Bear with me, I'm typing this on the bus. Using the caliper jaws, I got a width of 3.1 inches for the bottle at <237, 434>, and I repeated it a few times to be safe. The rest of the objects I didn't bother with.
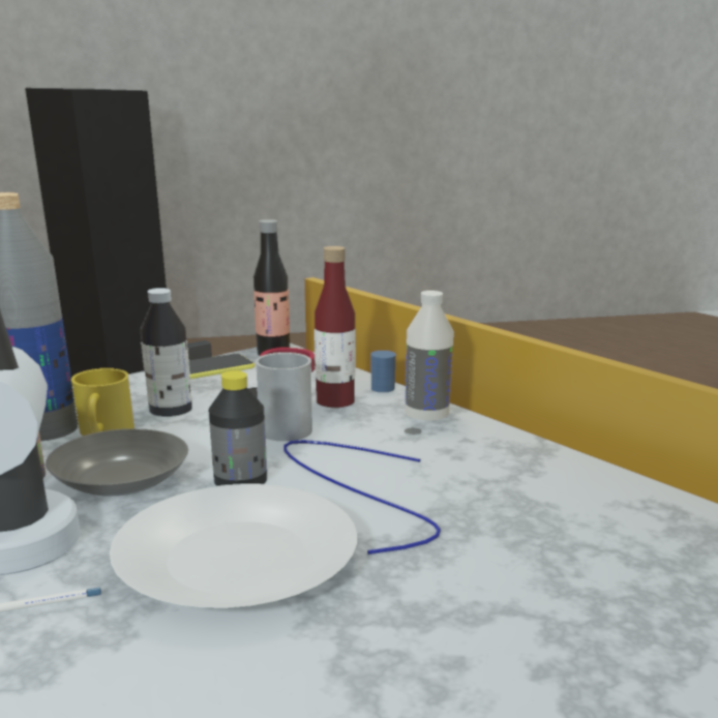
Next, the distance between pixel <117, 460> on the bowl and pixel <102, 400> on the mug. 5.2 inches
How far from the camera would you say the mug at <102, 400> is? 54.1 inches
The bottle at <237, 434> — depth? 46.9 inches
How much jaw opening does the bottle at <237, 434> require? 3.1 inches
